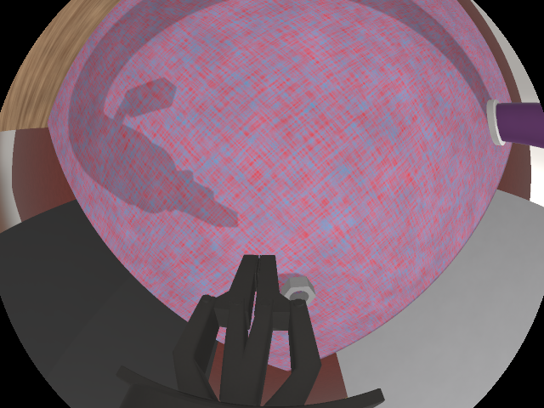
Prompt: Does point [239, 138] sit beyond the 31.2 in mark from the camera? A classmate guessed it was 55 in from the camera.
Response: No.

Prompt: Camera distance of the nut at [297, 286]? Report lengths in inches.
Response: 6.6 in.

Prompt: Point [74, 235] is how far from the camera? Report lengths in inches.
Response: 12.1 in.

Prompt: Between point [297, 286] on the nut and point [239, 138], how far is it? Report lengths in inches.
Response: 6 in.

